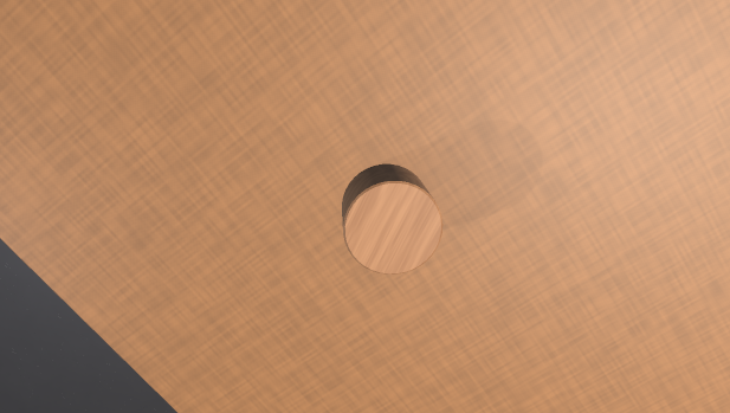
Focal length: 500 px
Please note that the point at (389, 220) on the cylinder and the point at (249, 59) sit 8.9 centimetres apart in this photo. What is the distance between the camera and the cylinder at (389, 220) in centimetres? 19.6 centimetres.
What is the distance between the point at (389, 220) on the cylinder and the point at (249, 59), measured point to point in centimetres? I get 8.9 centimetres.
